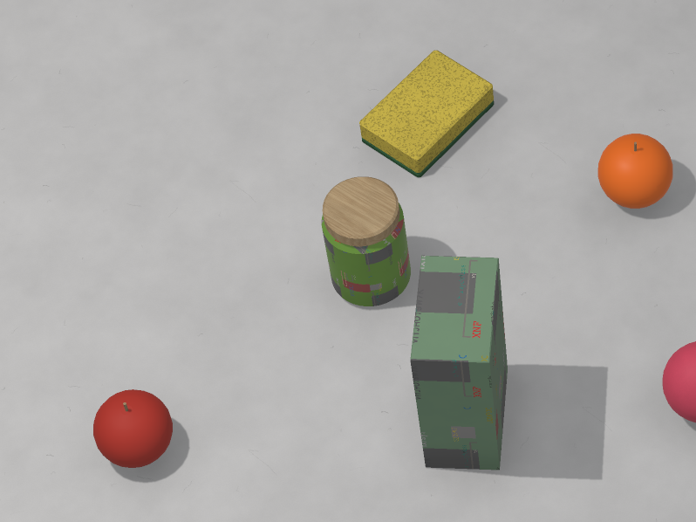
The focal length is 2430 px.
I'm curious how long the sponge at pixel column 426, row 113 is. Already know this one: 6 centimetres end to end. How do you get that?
Physical size = 6.0 cm (from the question)
Answer: 6.0 cm
